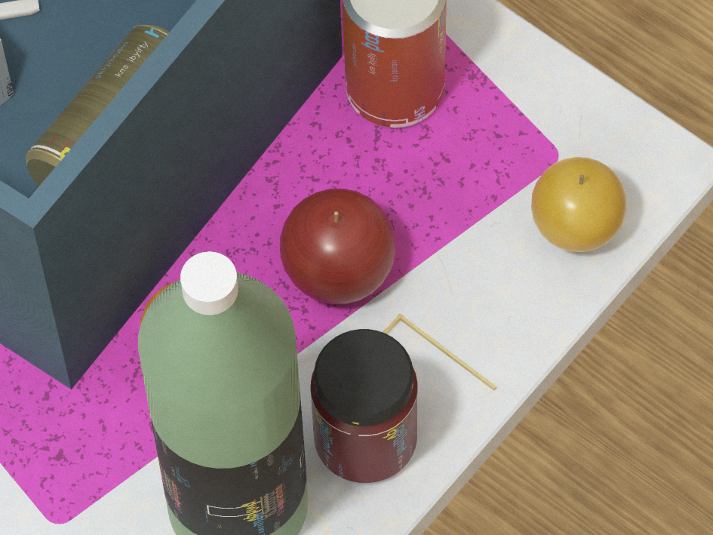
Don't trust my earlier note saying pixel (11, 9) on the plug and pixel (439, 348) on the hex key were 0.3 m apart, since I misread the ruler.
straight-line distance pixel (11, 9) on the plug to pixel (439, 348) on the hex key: 0.4 m
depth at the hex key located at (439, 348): 1.9 m
